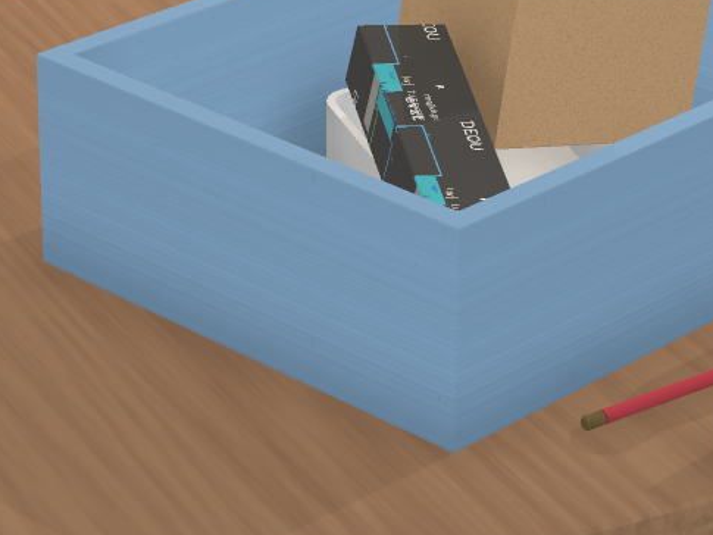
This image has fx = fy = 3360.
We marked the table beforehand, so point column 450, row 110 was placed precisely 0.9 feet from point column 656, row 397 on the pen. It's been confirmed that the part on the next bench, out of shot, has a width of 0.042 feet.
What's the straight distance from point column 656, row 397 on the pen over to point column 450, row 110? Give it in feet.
0.9 feet
